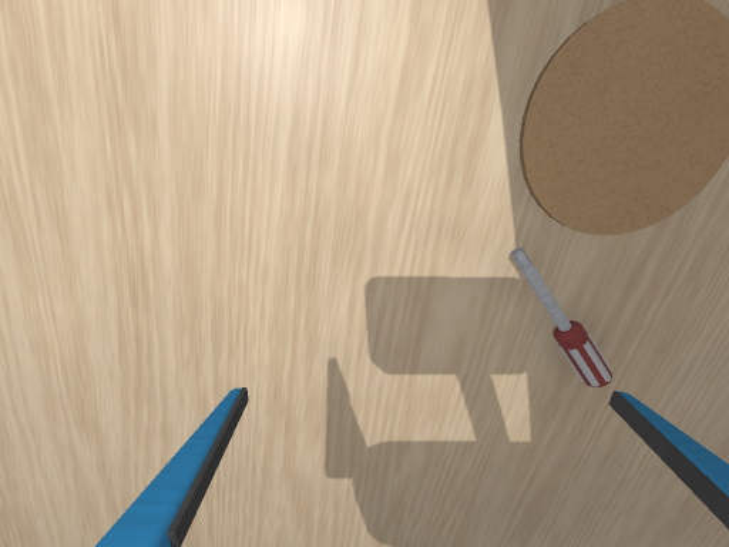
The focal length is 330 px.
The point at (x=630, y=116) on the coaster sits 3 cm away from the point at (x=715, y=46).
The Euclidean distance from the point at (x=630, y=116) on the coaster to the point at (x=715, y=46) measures 3 cm.
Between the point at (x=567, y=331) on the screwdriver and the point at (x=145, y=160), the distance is 17.2 cm.
